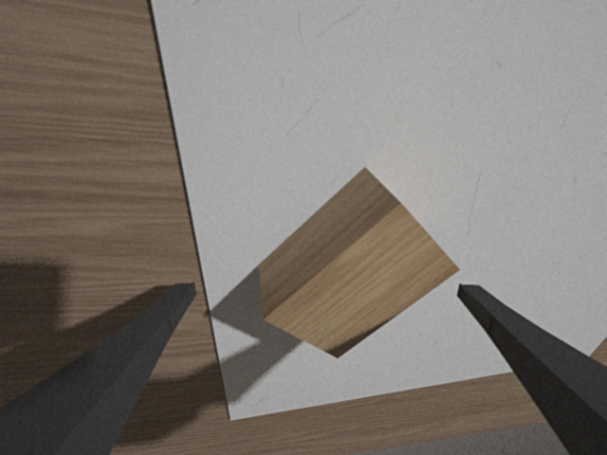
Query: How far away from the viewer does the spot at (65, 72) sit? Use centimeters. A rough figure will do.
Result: 8 cm
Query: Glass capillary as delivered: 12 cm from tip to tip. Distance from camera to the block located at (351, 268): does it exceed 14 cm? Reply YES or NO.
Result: NO
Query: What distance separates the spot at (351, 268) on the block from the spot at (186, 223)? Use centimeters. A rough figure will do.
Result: 6 cm
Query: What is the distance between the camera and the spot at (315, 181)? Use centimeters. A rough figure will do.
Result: 11 cm
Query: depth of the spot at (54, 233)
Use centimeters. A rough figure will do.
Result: 10 cm
